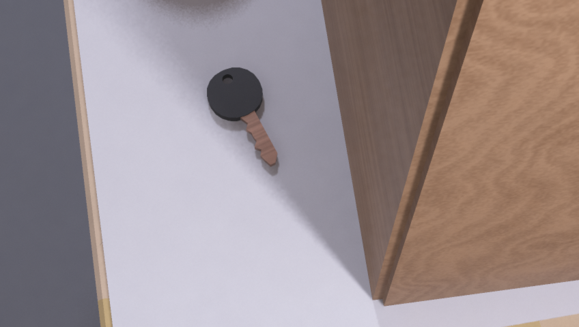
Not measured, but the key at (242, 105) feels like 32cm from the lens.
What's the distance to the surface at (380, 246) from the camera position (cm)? 34 centimetres
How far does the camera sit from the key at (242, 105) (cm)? 40.5 centimetres
